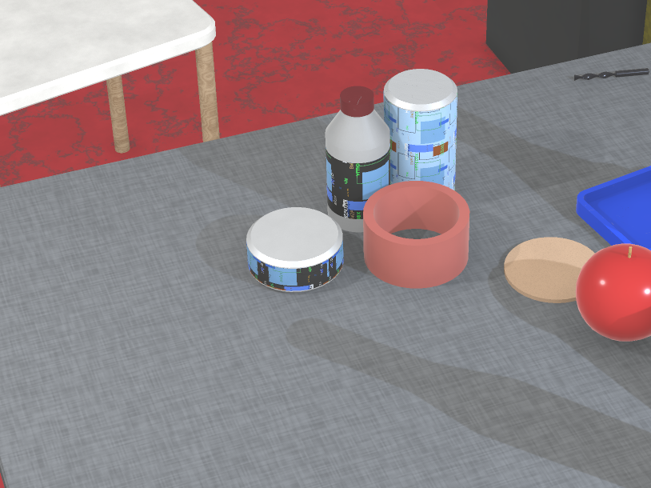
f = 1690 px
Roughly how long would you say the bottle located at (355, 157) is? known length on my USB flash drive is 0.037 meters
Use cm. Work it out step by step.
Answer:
Depth: about 151.5 cm
Endpoints: (357, 86), (357, 231)
Apparent size = 231 - 86 = 145 px
Real size = depth * apparent size / focal length = 151.5 * 145 / 1690 = 13.0 cm
